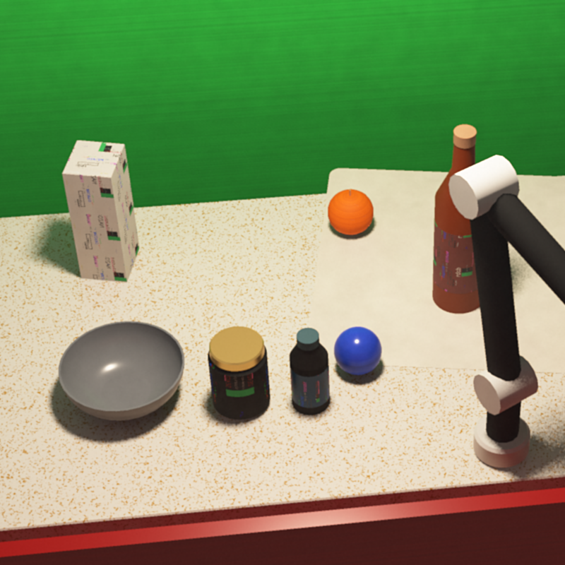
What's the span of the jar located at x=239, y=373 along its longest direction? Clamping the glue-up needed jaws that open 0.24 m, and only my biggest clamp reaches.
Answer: approximately 0.13 m
